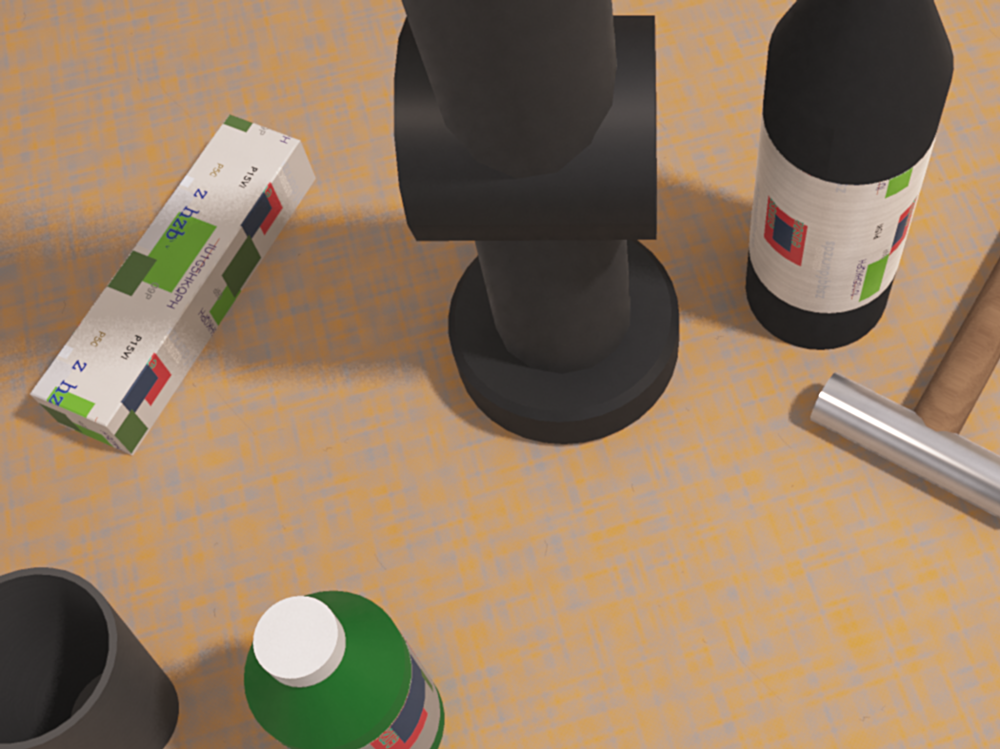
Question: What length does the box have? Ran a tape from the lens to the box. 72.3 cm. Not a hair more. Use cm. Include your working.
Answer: Depth = 72.3 cm (your figure)
Edges: (77, 430), (276, 132)
Size in pixels = √((276 − 77)² + (430 − 132)²) = 358 px
Focal length ≈ 1340 px
Physical size = depth × size in pixels ÷ focal length = 72.3 × 358 ÷ 1340 = 19.3 cm
